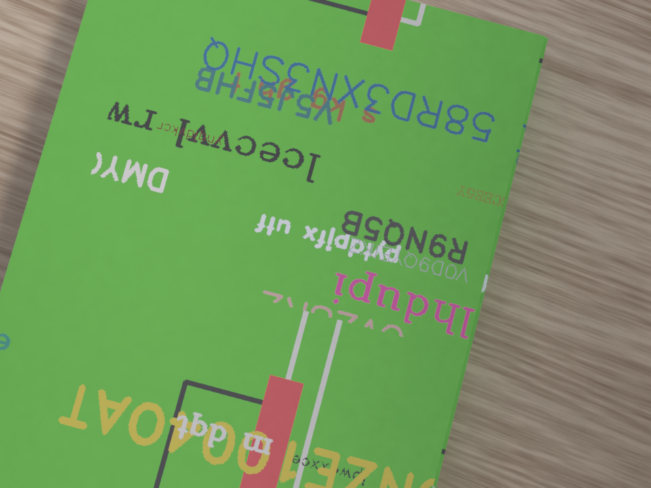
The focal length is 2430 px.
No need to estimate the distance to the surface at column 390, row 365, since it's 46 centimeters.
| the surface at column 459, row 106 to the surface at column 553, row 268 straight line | 4 centimeters. |
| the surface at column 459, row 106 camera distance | 47 centimeters. |
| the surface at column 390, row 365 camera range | 46 centimeters. |
